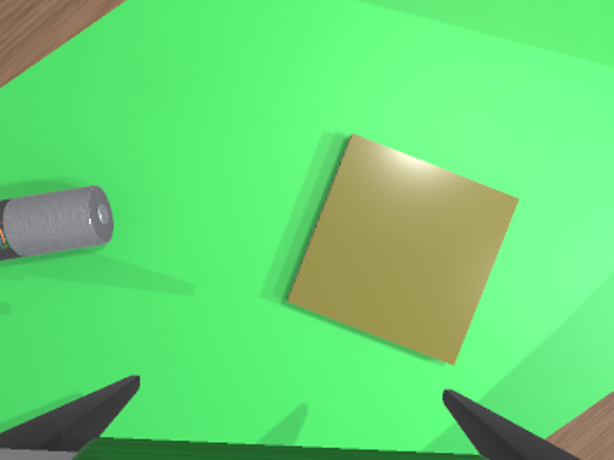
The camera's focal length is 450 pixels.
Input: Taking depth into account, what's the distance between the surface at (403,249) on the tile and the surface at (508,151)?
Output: 88 mm or so.
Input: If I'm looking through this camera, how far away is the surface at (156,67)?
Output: 262 mm or so.
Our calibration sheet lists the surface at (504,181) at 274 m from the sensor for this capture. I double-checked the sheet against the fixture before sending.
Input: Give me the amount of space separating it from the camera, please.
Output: 274 m can't be right. It looks like about 274 mm.
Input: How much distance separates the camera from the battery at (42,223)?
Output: 229 mm or so.
